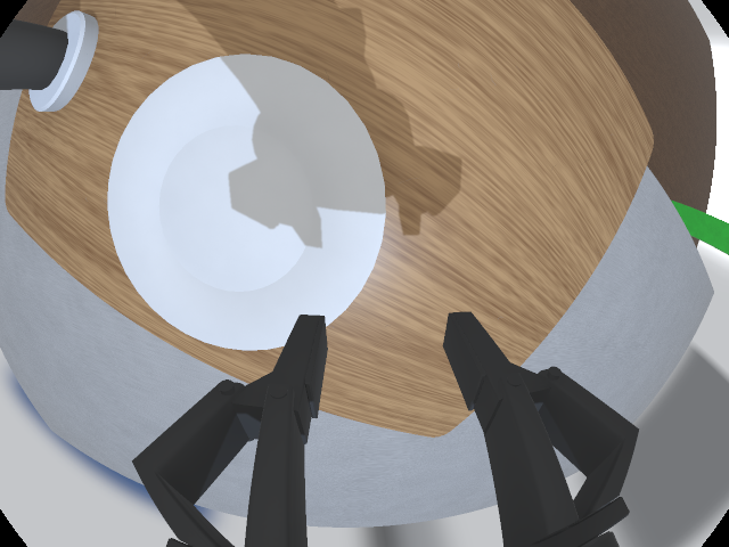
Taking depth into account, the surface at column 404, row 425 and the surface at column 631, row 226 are 0.333m apart.
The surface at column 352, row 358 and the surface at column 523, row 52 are 0.265m apart.
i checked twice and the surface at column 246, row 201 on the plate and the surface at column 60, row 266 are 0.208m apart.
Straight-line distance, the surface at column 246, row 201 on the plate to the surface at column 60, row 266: 0.208m.
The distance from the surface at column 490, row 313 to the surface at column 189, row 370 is 0.246m.
